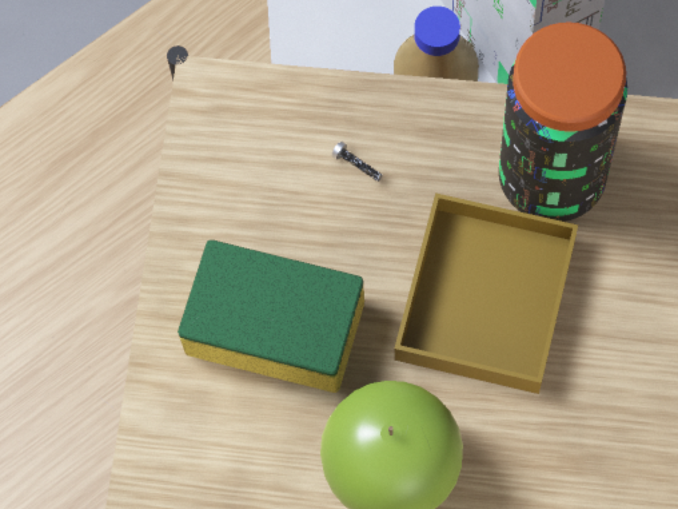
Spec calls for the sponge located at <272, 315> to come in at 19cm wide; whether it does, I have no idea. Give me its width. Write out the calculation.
Distance from the camera ≈ 109.1 cm
Edges: (257, 371), (285, 257)
Size in pixels = √((285 − 257)² + (371 − 257)²) = 117 px
Focal length ≈ 1860 px
True size = distance from the camera × size in pixels / focal length = 109.1 × 117 / 1860 = 6.9 cm
